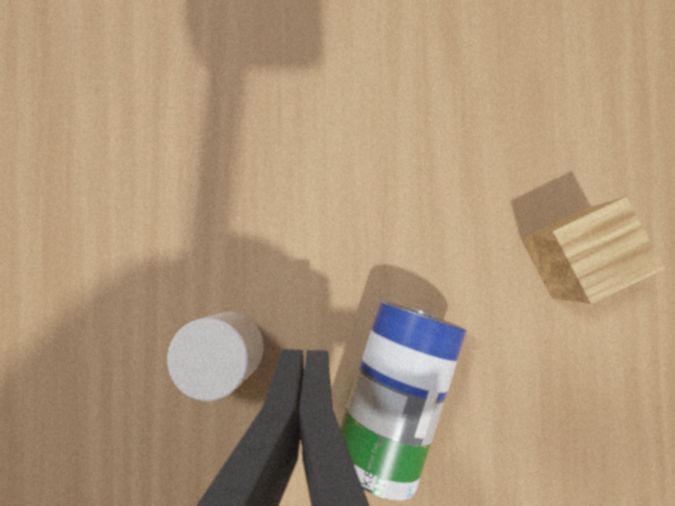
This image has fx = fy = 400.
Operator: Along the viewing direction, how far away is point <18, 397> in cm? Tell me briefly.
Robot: Roughly 17.2 centimetres from the viewpoint.
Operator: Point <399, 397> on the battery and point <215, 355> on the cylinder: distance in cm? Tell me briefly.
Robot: approx 6.7 centimetres
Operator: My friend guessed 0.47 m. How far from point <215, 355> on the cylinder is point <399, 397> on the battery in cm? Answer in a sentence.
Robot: I get 6.7 centimetres.
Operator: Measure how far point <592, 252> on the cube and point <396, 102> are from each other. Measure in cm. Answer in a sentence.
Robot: That's roughly 9.6 centimetres.
